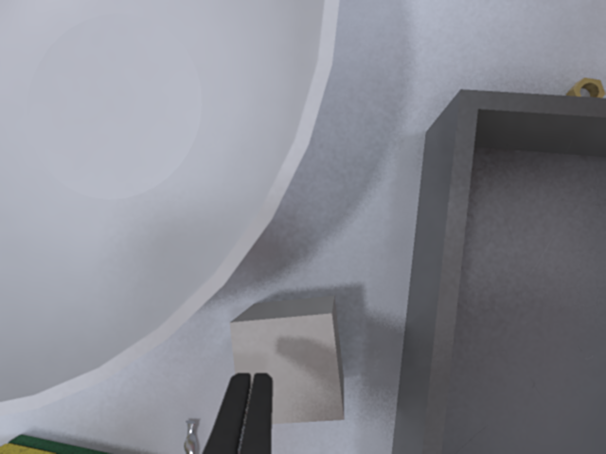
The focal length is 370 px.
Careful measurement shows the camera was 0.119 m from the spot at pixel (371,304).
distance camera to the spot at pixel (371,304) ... 0.119 m.
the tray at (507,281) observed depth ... 0.112 m.
